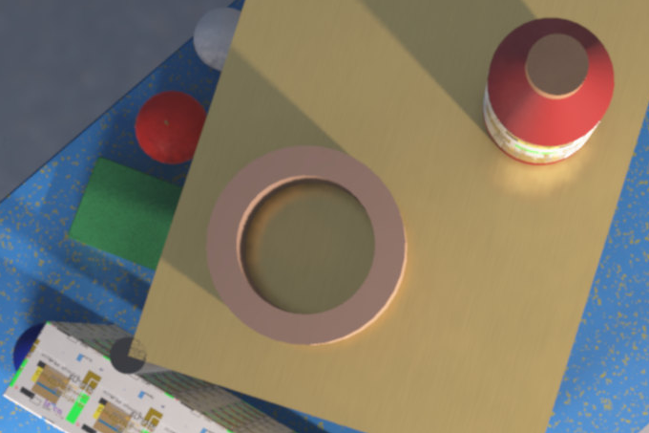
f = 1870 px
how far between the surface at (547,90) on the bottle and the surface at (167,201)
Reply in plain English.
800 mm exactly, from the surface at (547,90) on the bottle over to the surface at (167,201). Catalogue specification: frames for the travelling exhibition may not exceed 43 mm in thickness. I get 800 mm.
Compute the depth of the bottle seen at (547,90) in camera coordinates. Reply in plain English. The camera is 981 mm from the bottle seen at (547,90).
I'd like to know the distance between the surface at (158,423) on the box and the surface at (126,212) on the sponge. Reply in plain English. Straight line: 344 mm.
